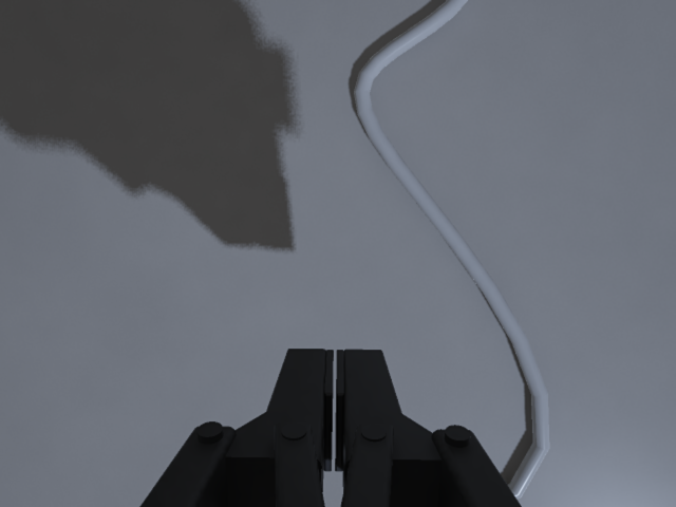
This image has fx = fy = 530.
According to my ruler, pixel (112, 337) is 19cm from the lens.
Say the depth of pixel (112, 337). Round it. 19cm
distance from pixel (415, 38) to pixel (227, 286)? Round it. ~10cm
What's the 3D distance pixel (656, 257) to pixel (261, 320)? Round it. ~13cm
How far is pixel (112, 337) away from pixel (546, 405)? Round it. ~15cm
